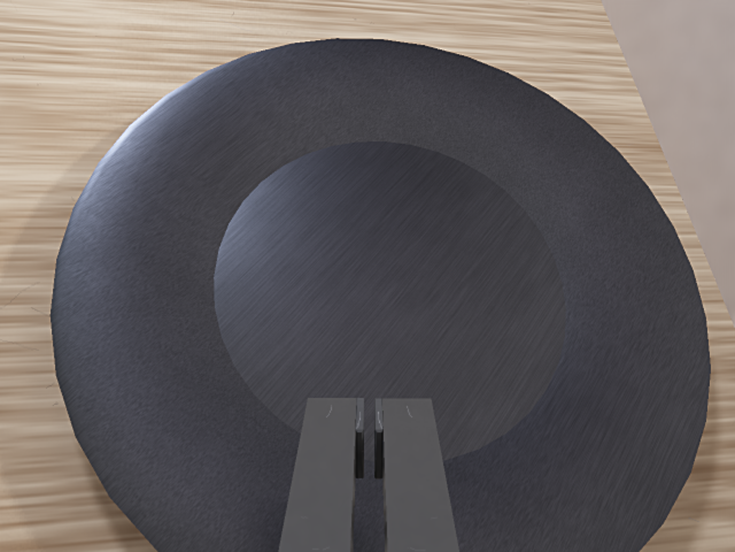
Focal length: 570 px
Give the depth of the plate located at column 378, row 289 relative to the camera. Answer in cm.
Somewhere near 23.5 cm.
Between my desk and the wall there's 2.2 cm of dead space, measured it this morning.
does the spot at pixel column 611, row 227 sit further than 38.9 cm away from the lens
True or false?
False.
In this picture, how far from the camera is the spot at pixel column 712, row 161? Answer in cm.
73 cm or so.
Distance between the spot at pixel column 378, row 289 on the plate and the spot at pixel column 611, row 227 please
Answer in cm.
approx 11.2 cm
